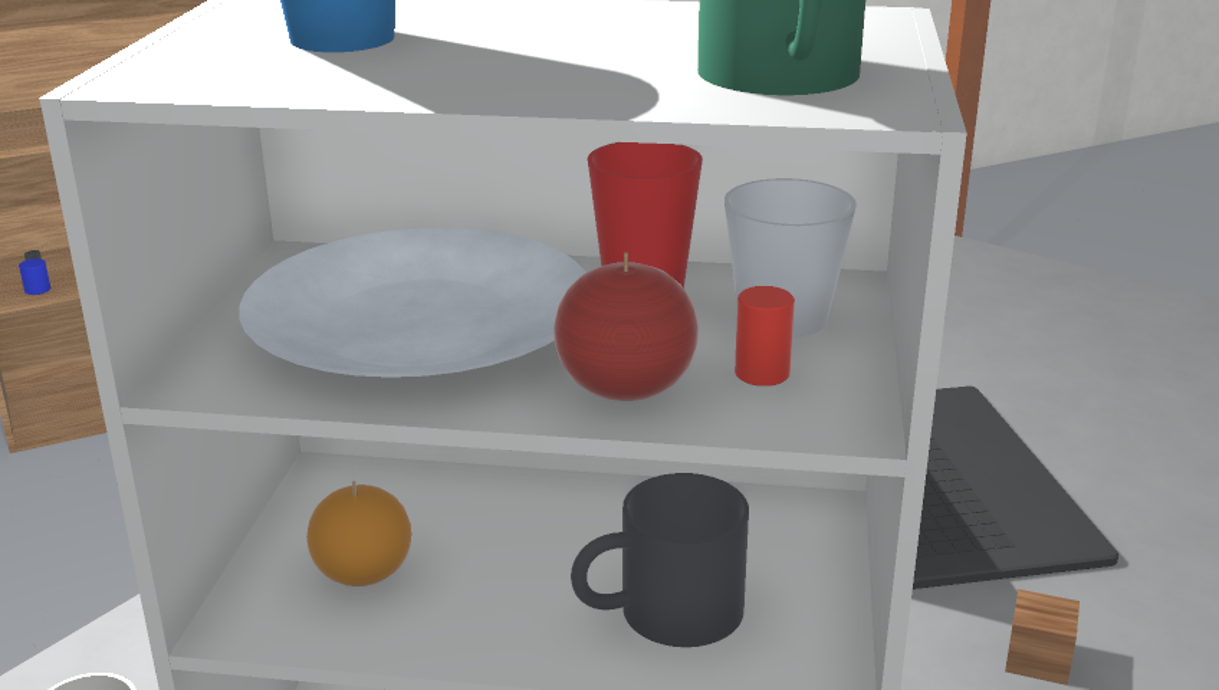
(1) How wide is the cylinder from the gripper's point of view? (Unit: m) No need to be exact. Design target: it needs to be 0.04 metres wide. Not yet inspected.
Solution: 0.03 metres
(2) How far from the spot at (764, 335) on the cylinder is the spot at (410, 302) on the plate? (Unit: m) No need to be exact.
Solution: 0.24 metres
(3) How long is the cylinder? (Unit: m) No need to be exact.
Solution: 0.06 metres
